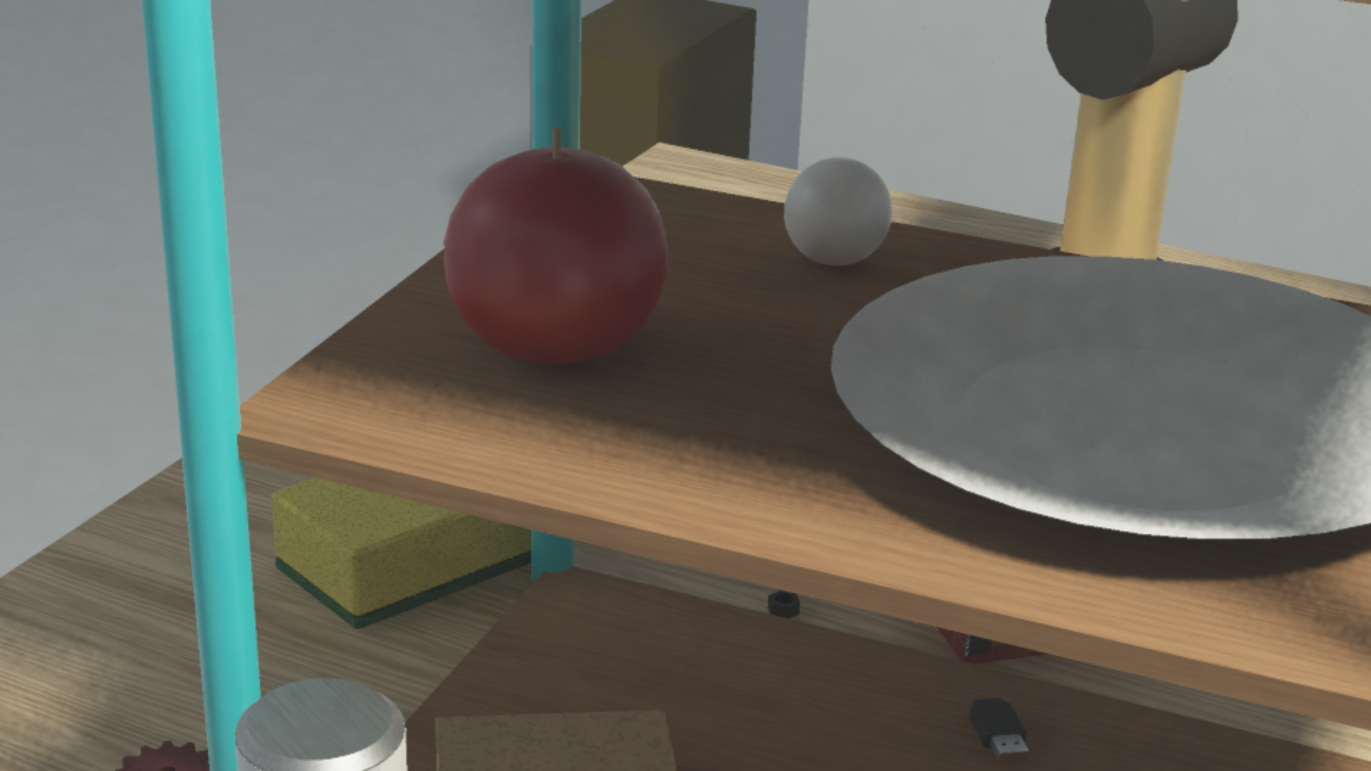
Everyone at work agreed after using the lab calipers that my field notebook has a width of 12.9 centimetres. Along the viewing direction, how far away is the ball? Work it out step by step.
True size ~ 3.9 cm
Edge pixels: (790, 235), (886, 187)
Size in pixels = sqrt((886 - 790)**2 + (235 - 187)**2) = 107 px
Focal length ~ 2250 px
Depth = focal length * true size / size in pixels = 2250 * 3.9 / 107 = 82.0 cm
